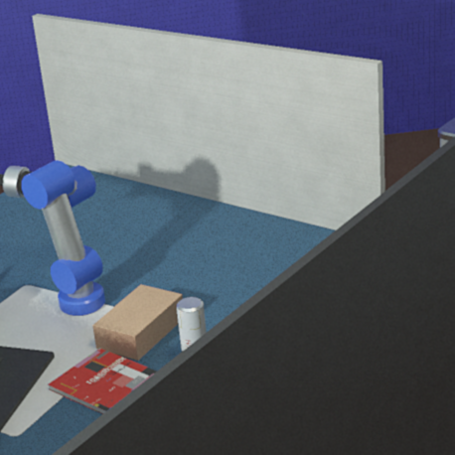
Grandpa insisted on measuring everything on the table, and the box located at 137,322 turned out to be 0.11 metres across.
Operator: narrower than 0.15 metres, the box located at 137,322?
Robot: yep
